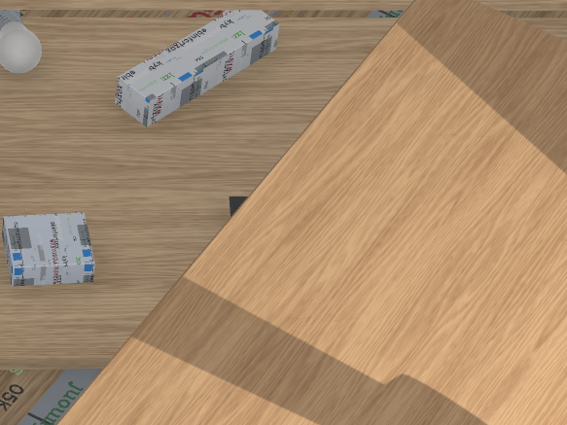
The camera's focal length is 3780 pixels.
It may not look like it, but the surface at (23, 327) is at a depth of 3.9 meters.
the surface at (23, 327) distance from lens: 3.9 meters
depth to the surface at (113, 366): 2.65 meters
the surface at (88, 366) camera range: 3.89 meters
